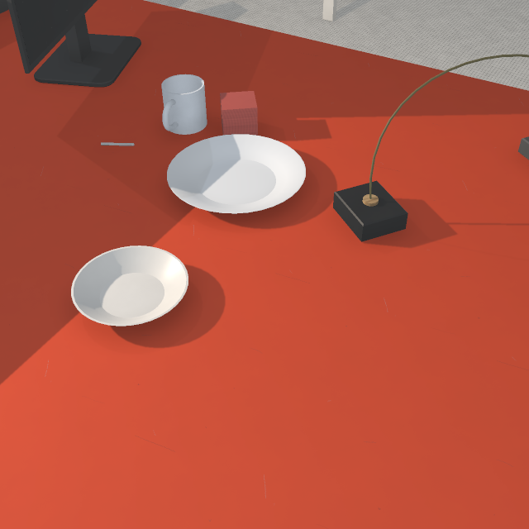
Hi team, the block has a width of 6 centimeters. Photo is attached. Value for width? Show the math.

Real size = 6.0 cm (from the question)
There's nothing to calculate: the width is 6.0 cm.
